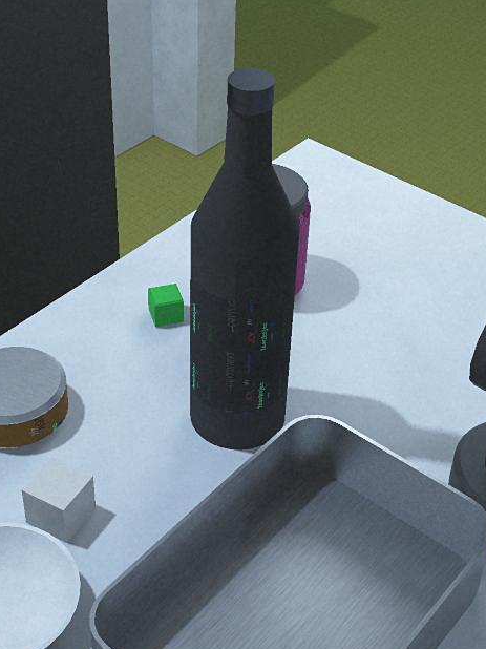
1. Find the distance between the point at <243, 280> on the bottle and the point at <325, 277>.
~28.5 cm
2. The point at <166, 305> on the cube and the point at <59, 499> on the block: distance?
~23.2 cm
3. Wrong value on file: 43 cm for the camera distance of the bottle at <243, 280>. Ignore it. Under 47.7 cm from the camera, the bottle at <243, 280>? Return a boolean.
false
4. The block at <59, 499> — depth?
~77.2 cm
